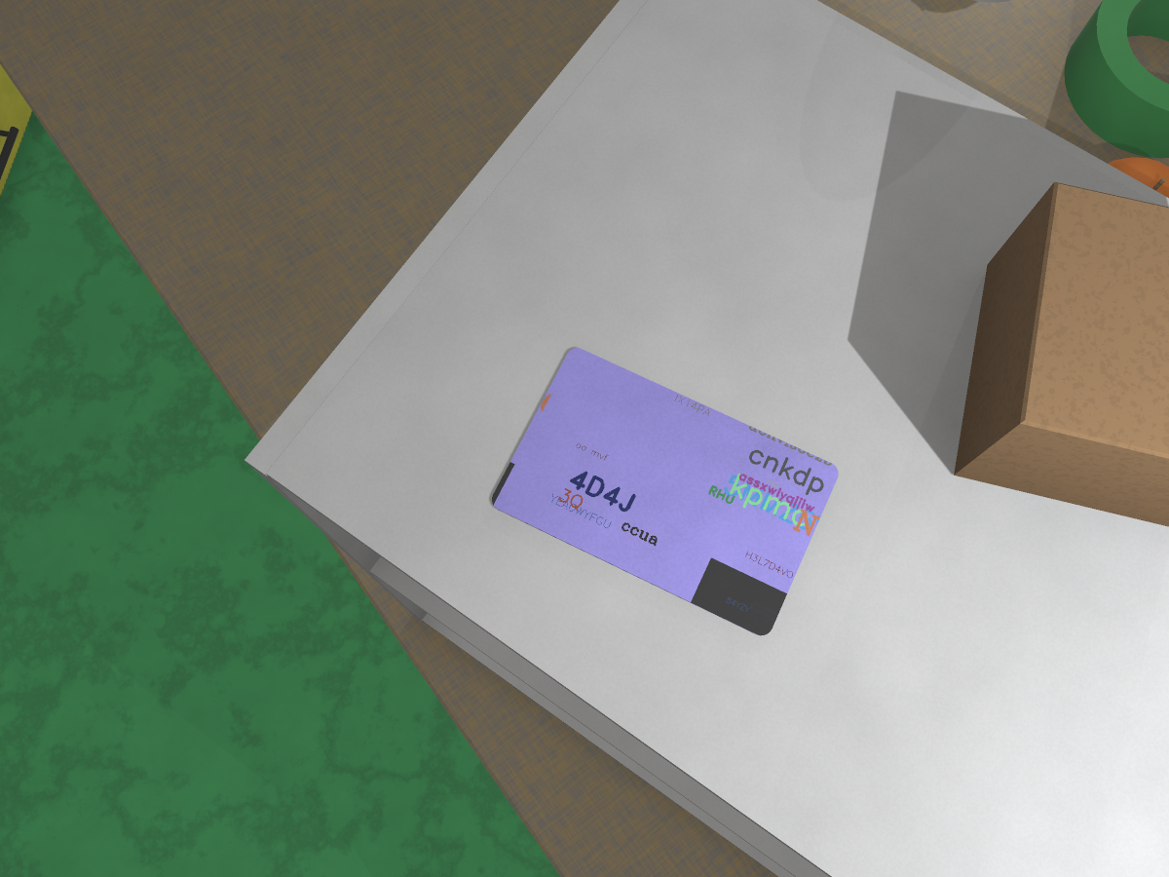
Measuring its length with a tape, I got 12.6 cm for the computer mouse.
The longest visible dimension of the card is 8.6 cm.
